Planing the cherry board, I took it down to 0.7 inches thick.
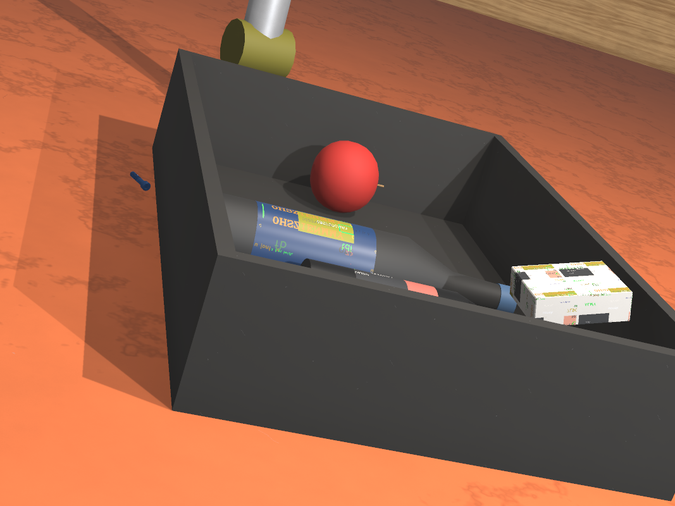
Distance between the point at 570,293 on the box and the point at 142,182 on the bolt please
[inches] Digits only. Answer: 18.8
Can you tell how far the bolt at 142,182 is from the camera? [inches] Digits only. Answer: 47.9
